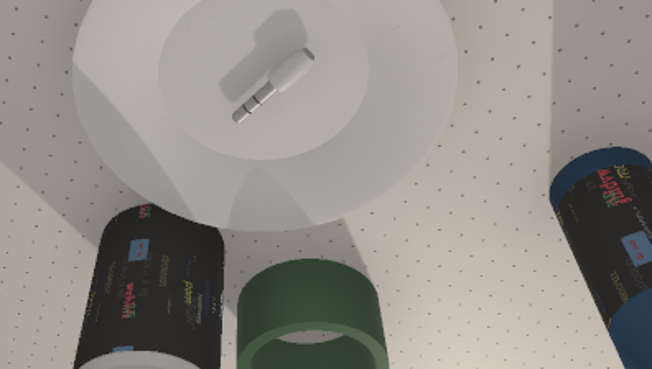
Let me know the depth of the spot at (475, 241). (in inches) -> 18.4 inches
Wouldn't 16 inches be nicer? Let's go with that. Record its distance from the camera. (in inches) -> 18.4 inches
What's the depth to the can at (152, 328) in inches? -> 14.1 inches
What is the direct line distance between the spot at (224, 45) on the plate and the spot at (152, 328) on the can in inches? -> 5.5 inches
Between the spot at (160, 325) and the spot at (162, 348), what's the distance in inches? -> 0.5 inches
